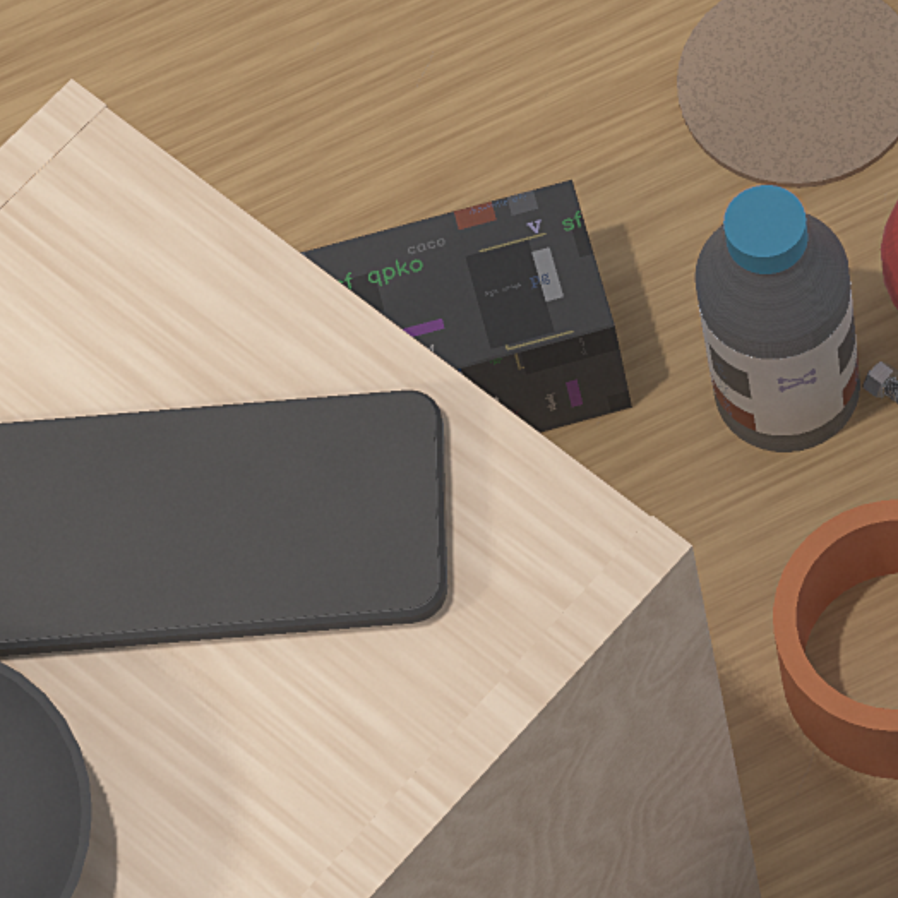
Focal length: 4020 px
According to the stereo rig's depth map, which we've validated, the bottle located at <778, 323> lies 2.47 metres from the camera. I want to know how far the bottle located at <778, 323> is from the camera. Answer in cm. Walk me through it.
Distance from the camera = 247.0 cm (from the question)
Answer: 247.0 cm
